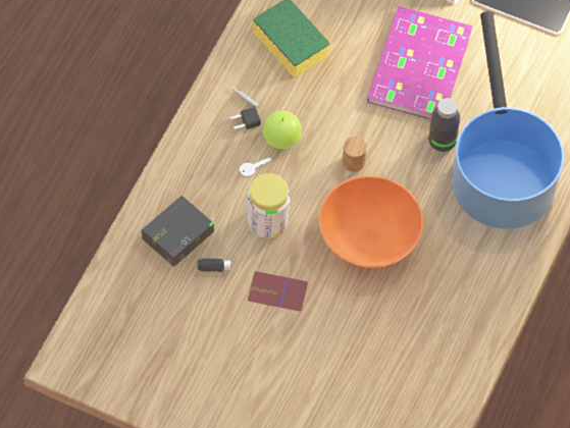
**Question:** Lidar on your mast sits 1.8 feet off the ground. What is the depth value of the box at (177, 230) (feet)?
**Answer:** Around 15.3 feet

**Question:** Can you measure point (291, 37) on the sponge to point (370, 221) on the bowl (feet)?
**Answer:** Around 1.1 feet

